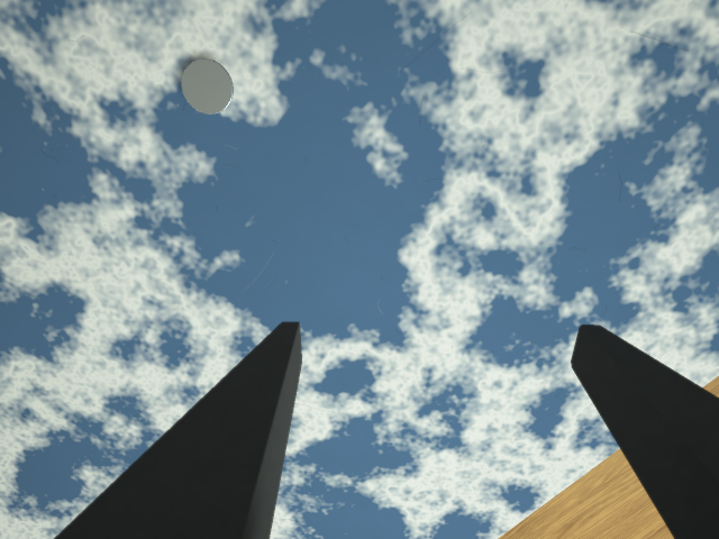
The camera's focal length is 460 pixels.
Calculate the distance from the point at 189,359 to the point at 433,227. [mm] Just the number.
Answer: 175
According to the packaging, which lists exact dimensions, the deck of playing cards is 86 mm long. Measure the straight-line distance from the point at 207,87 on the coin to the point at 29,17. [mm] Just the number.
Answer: 89
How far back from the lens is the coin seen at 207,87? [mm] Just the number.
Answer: 229
